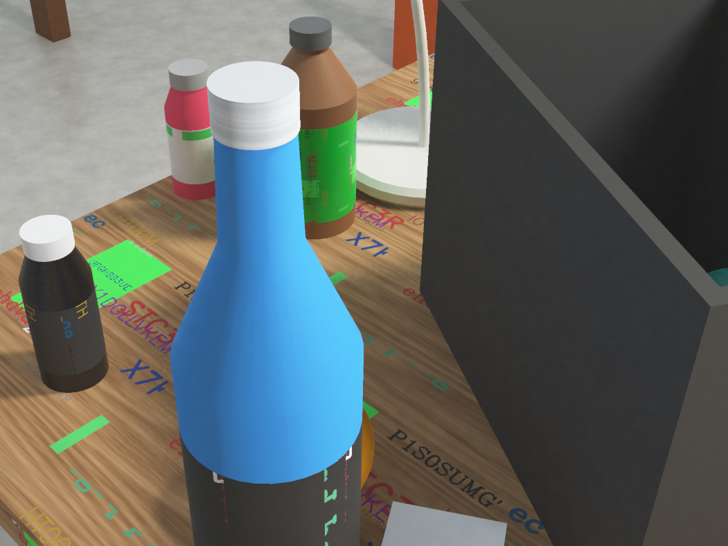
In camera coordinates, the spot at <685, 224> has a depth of 731 mm.
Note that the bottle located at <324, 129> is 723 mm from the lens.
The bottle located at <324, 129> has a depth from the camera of 723 mm.
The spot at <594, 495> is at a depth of 490 mm.
